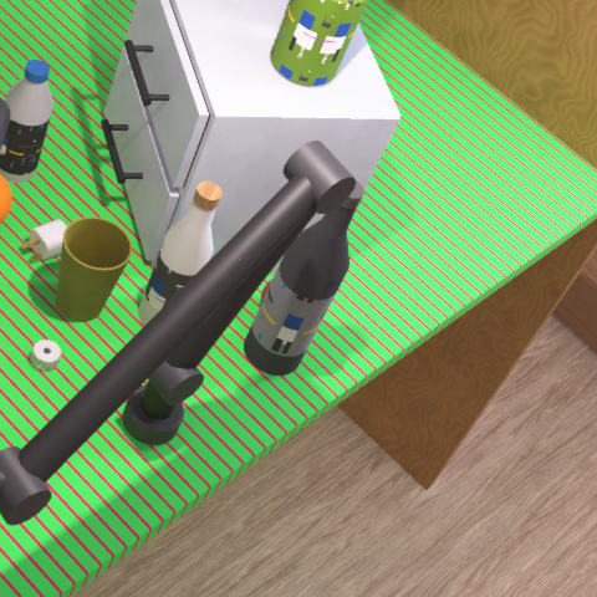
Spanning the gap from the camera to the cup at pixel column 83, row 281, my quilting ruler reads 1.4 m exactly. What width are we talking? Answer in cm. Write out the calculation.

Depth = 140.0 cm (as stated)
Endpoints: (60, 266), (121, 273)
Size in the image = √((121 − 60)² + (273 − 266)²) = 61 px
Focal length ≈ 1510 px
True size = depth × size in the image ÷ focal length = 140.0 × 61 ÷ 1510 = 5.7 cm
